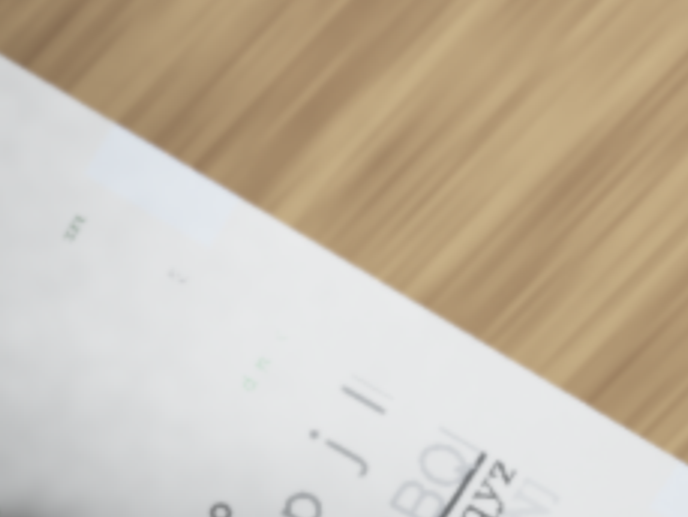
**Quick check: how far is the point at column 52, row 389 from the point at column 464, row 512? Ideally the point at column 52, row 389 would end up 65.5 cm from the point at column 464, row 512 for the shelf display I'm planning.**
About 5.9 cm

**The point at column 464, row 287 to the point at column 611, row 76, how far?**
About 3.4 cm

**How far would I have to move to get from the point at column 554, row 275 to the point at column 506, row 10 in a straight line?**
About 3.6 cm

